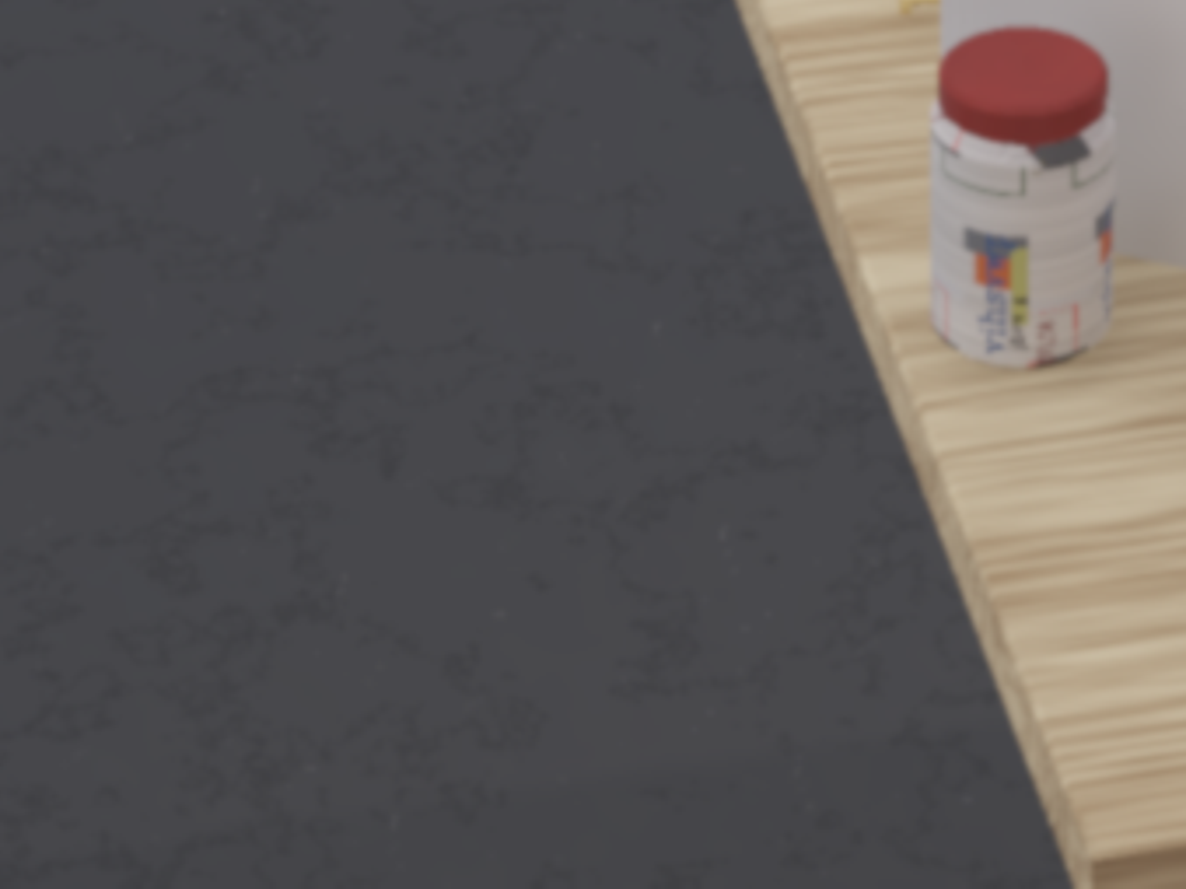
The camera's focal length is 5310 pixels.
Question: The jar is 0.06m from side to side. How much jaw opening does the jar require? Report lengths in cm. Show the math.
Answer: Real span = 6.0 cm (as stated)
There's nothing to calculate: the width is 6.0 cm.
